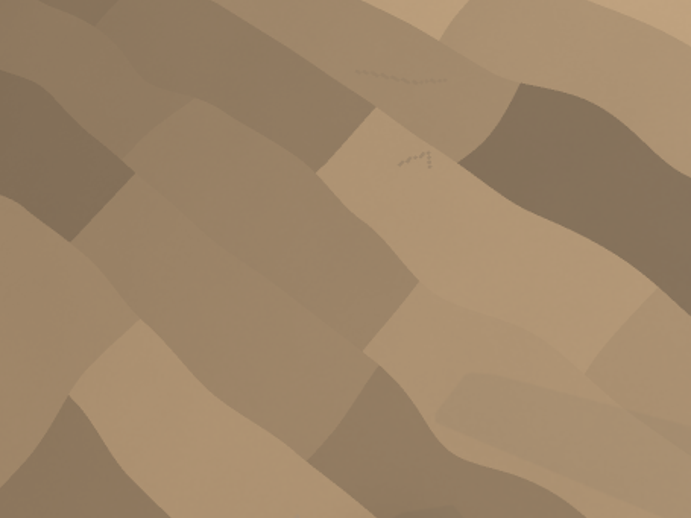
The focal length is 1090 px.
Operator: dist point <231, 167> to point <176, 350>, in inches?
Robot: That's roughly 1.3 inches.
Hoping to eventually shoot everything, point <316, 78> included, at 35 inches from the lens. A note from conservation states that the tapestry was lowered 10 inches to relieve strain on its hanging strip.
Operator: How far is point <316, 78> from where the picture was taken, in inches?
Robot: It's roughly 7.6 inches from the lens.
